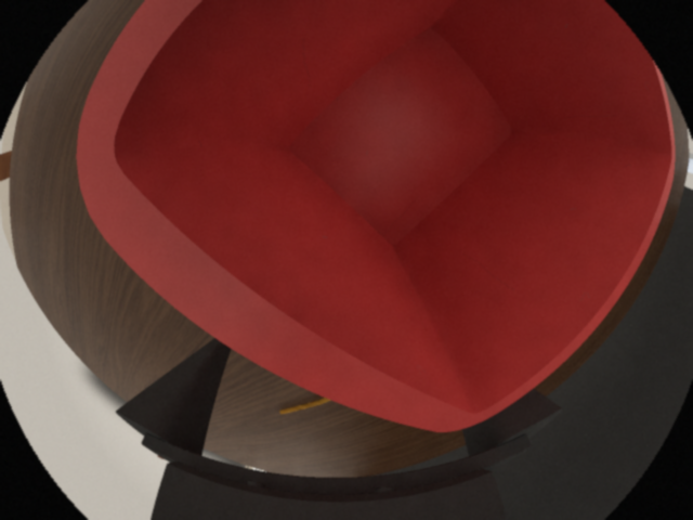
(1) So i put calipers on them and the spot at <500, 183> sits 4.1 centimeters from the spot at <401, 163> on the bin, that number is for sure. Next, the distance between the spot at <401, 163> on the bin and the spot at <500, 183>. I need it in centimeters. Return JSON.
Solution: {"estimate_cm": 4.1}
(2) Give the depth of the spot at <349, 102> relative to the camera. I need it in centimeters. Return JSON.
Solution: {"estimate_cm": 7.4}
